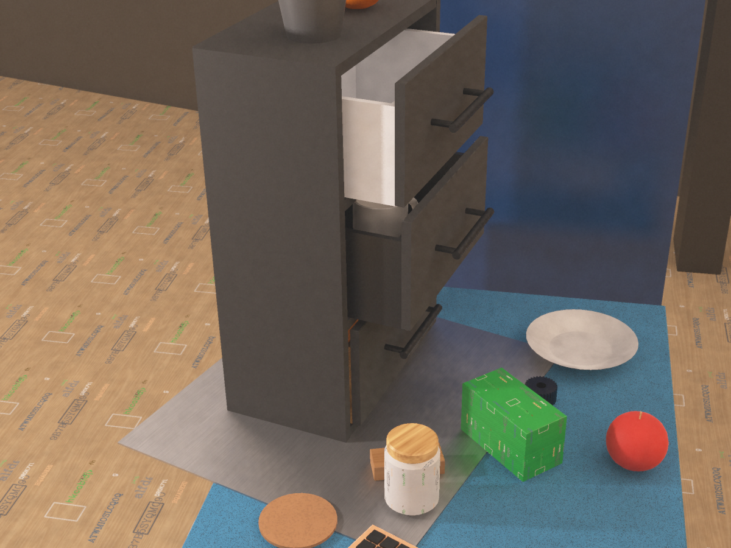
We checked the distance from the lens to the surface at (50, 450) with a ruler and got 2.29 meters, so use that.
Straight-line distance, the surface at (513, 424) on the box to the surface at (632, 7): 0.56 meters.
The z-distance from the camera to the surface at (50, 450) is 2.29 meters.
